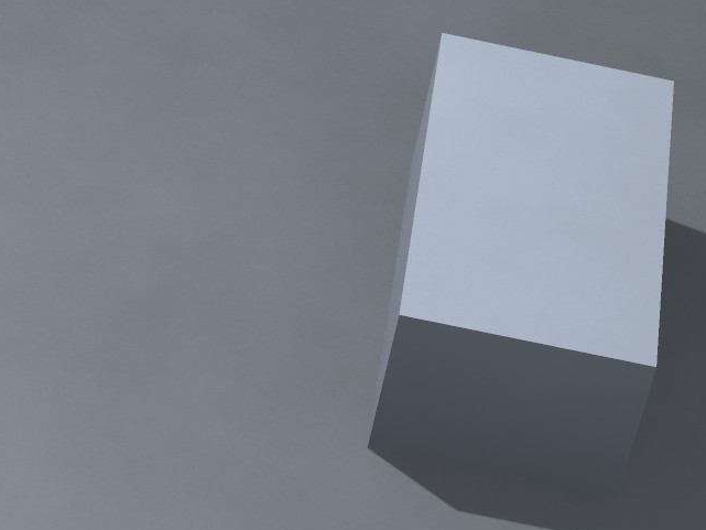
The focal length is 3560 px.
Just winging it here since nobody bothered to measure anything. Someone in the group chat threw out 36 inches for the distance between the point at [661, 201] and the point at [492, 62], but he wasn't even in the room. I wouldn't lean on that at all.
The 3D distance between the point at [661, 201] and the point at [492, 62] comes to 2 inches.
